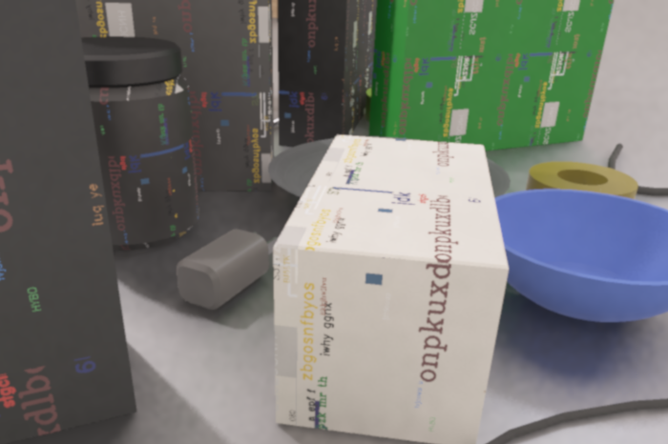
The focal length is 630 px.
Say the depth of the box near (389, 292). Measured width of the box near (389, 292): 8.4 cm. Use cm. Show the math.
True size ~ 8.4 cm, as given
Opposite edges: (274, 270), (502, 300)
Apparent size = sqrt((502 - 274)**2 + (300 - 270)**2) = 230 px
Distance from the camera = focal length * true size / apparent size = 630 * 8.4 / 230 = 23.0 cm
